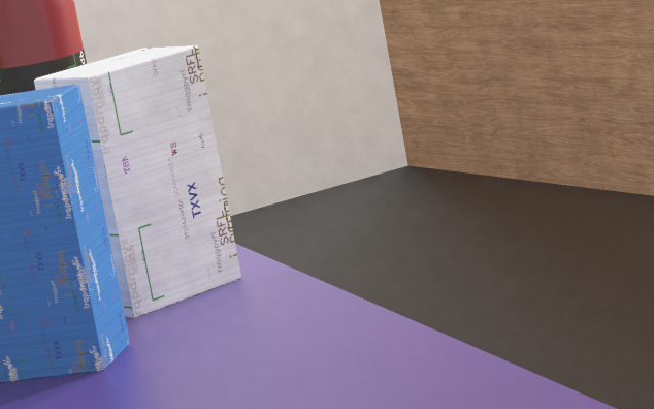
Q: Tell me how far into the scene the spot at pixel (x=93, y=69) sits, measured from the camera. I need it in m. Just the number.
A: 1.63
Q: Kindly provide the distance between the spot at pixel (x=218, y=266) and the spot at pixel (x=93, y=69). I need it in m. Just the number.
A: 0.16
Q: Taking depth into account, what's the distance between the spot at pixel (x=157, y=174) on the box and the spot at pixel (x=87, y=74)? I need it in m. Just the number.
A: 0.08
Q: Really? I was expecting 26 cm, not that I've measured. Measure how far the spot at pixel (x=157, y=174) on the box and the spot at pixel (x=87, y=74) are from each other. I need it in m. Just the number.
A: 0.08
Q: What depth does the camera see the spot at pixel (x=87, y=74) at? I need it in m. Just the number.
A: 1.61
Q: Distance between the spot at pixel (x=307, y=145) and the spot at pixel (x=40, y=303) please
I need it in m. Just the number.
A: 4.45
